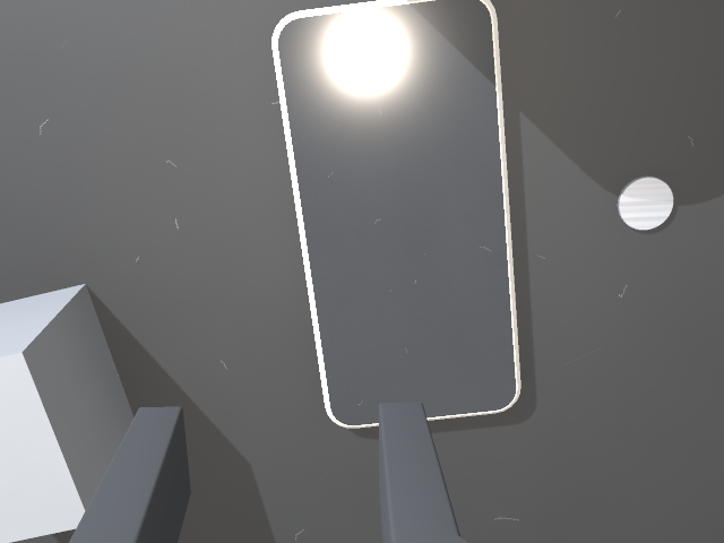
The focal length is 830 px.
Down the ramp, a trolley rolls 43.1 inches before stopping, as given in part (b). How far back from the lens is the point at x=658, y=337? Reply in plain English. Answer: 11.6 inches, roughly.
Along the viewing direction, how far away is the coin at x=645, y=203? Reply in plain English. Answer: Maybe 11 inches.
